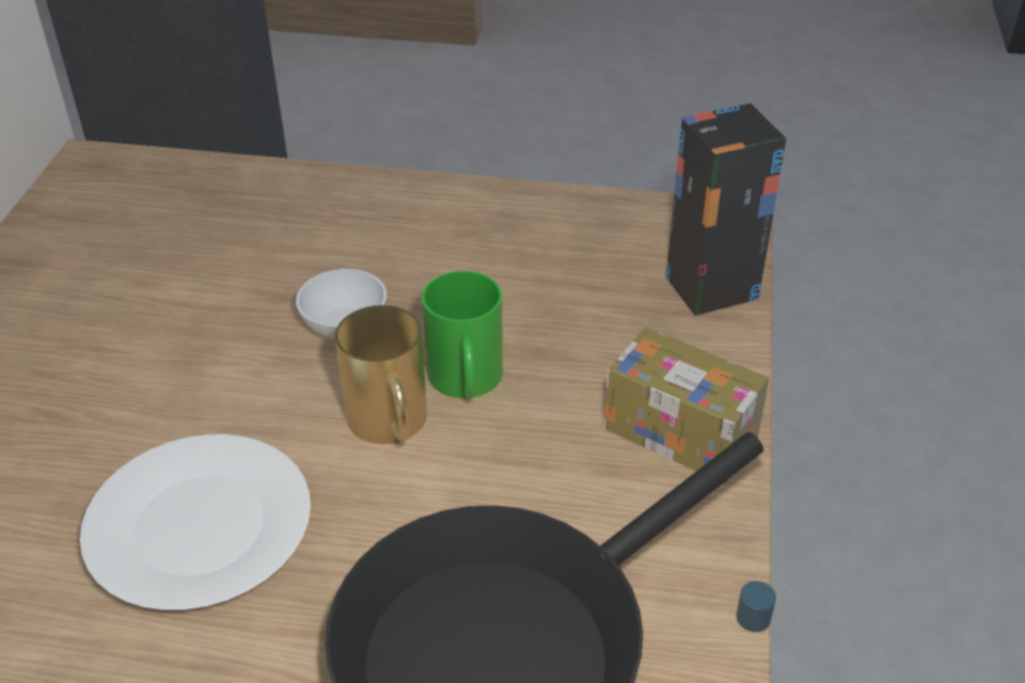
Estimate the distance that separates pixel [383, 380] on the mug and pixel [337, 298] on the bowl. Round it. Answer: 22 cm
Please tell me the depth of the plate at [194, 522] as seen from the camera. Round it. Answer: 103 cm
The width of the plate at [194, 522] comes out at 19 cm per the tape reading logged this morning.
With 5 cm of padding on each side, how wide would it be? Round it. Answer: 29 cm
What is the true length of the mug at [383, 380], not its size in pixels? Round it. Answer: 13 cm
